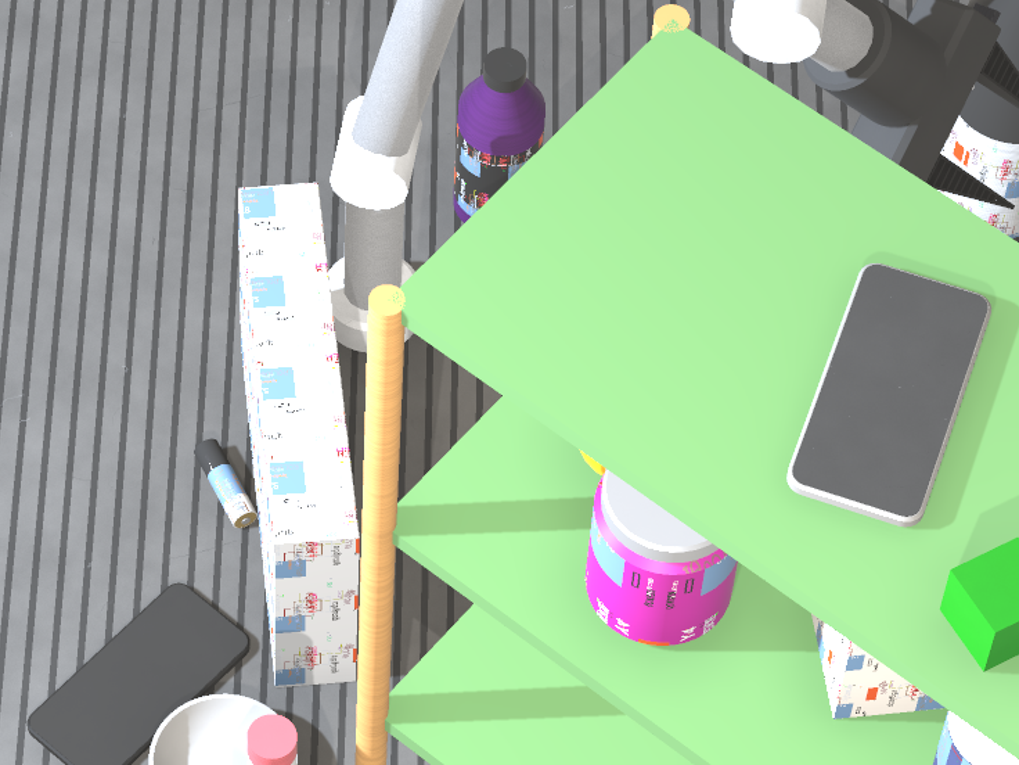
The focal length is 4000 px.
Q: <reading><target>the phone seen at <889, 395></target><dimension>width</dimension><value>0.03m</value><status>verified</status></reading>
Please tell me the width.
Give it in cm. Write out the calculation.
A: Real size = 3.0 cm (given)
No estimate is needed, so the answer is 3.0 cm.
